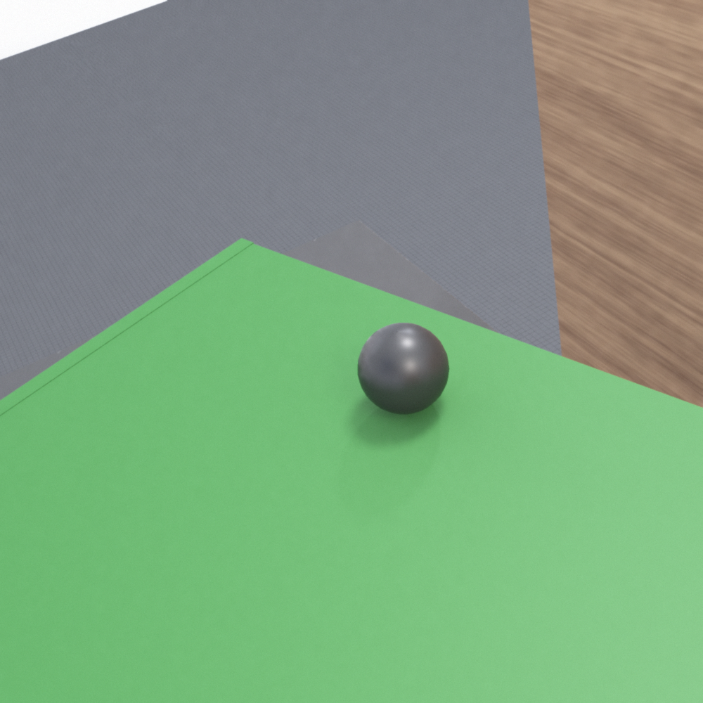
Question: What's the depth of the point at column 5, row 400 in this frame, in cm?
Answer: 52.6

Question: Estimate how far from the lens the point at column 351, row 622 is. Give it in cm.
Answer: 37.4

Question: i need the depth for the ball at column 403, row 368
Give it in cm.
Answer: 43.1

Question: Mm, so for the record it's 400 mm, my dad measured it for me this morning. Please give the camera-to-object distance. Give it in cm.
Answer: 40

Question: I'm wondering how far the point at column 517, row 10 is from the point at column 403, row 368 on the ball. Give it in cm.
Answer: 329.8

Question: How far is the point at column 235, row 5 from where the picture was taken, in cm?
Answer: 407.3

